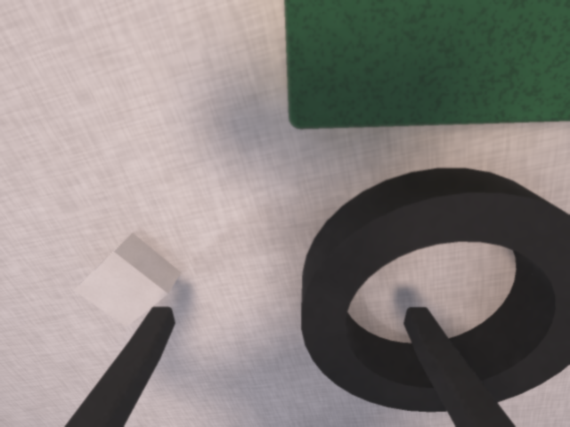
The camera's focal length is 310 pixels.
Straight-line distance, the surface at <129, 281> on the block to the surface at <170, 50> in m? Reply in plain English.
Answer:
Measured in 3D, the distance from the surface at <129, 281> on the block to the surface at <170, 50> is 0.093 meters.
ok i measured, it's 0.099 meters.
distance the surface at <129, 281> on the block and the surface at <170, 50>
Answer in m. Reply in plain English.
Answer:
Going straight from the surface at <129, 281> on the block to the surface at <170, 50> covers 0.099 meters.
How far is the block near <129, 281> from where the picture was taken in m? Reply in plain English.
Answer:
Along the camera's viewing axis, the block near <129, 281> is 0.14 meters out.
